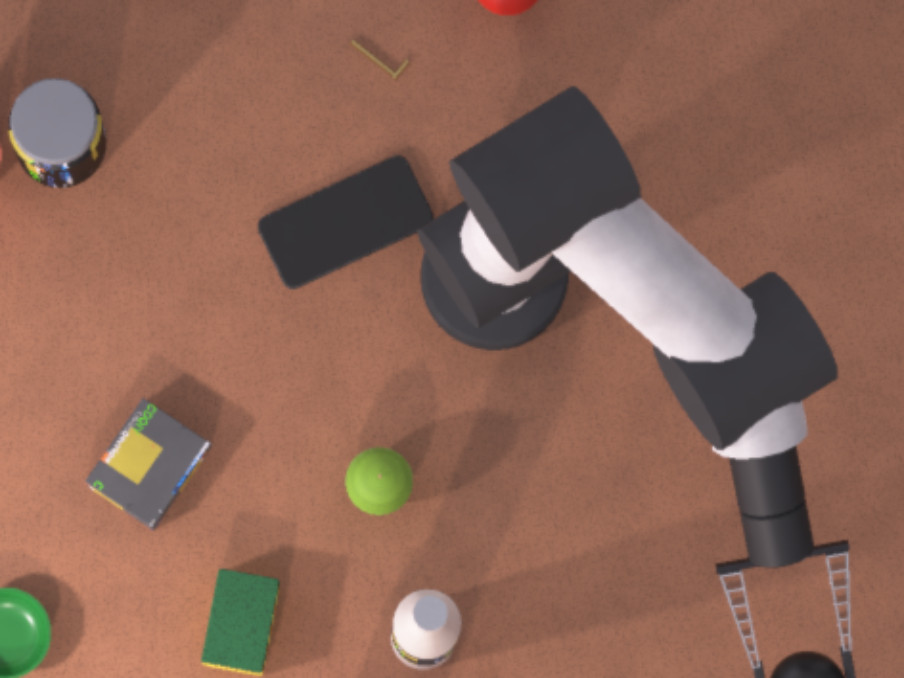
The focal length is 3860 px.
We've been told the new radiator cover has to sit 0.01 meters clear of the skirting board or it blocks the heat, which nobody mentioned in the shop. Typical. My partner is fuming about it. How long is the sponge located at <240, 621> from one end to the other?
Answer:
approx. 0.09 meters
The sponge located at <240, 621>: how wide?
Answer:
approx. 0.06 meters
